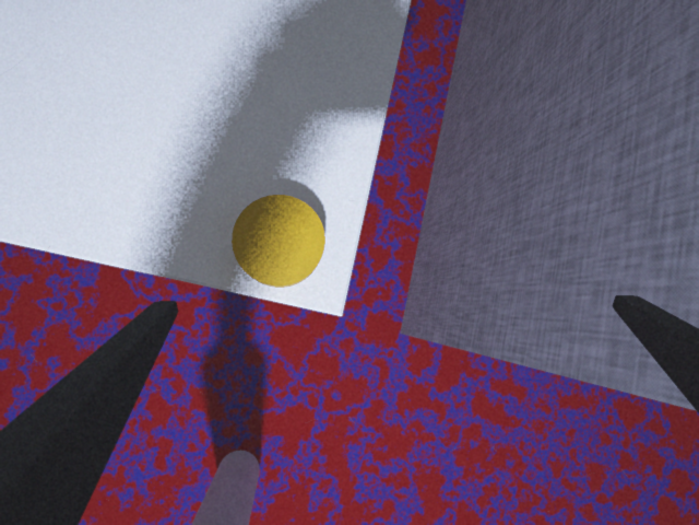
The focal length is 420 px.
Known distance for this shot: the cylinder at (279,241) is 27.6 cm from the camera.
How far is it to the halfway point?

13.8 cm

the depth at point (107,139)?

29.3 cm

